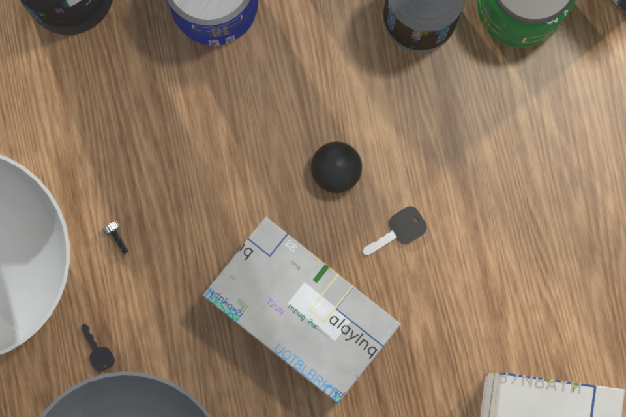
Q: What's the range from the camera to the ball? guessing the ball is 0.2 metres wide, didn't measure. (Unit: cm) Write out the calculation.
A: Actual size: about 4.2 cm
Opposite edges: (318, 185), (354, 149)
Size in the image = sqrt((354 - 318)^2 + (185 - 149)^2) = 51 px
Focal length: about 2170 px
Depth = focal length * actual size / size in the image = 2170 * 4.2 / 51 = 178.7 cm
